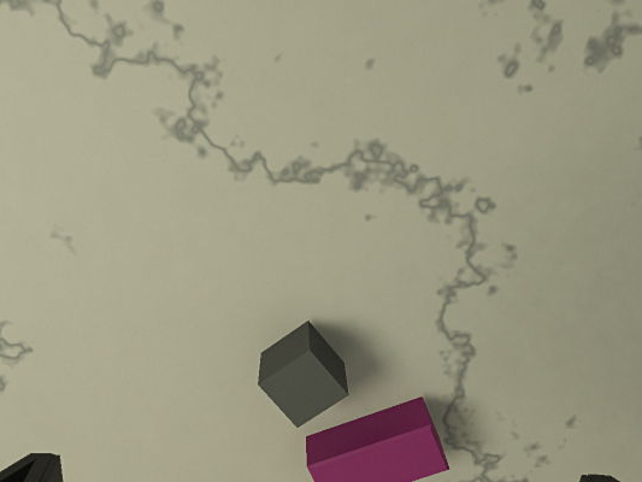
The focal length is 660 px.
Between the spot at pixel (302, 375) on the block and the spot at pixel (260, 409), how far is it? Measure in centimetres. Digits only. 4.5
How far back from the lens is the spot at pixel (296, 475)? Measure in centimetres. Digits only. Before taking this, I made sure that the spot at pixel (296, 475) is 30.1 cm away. 30.1
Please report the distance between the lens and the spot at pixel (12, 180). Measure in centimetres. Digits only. 25
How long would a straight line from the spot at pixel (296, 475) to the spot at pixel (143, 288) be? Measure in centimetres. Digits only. 11.3
